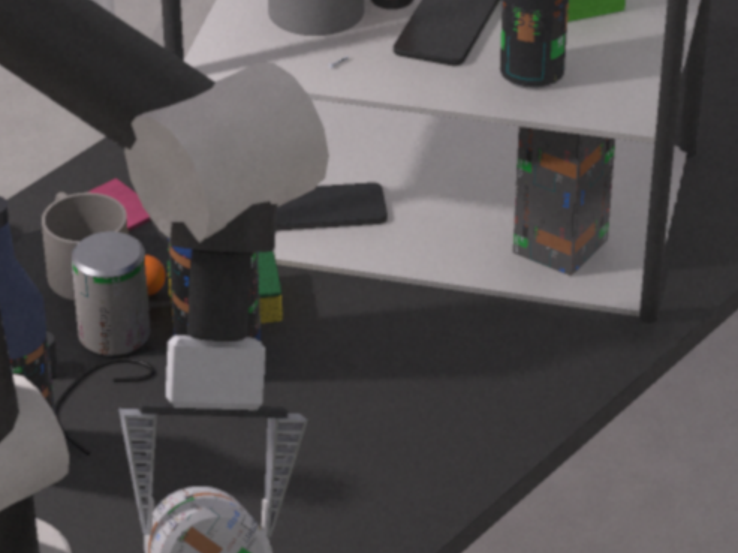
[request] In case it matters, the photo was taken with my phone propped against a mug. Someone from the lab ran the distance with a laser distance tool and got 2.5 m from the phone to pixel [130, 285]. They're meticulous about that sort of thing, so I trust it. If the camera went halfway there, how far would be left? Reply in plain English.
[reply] Going by the figure you gave, it's 1.25 m.
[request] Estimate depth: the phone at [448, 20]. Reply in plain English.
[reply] 2.62 m.
